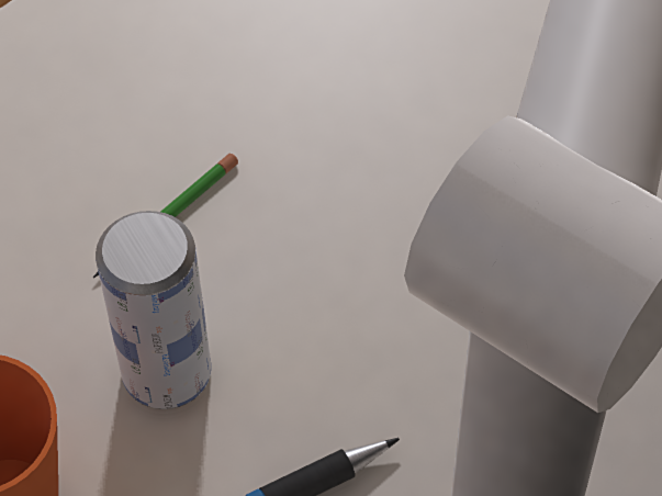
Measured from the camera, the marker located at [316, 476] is 985 mm away.
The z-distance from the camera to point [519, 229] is 525 mm.
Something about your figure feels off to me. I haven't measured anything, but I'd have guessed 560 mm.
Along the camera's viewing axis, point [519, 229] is 525 mm out.
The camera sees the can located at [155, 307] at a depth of 930 mm.
